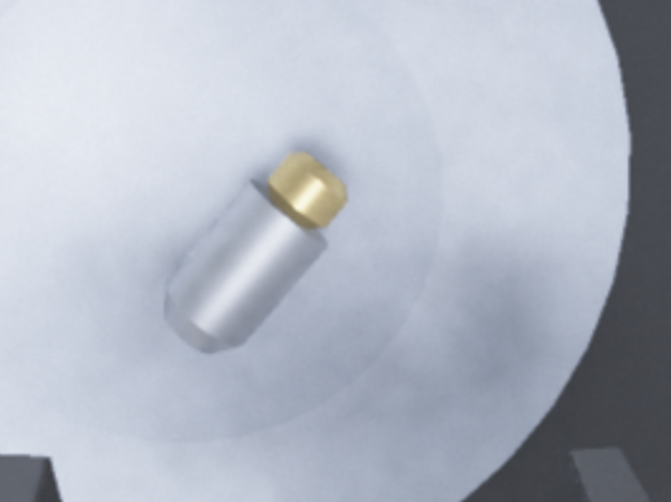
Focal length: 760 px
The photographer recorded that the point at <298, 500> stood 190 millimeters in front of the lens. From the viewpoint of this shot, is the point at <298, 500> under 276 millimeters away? Yes.
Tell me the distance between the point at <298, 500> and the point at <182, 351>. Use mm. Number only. 51
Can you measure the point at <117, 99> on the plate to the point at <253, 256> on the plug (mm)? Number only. 45
